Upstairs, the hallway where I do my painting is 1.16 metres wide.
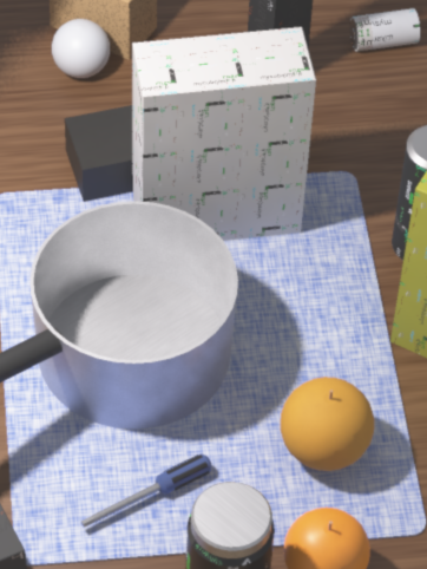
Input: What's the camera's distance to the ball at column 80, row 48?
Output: About 1.92 metres.
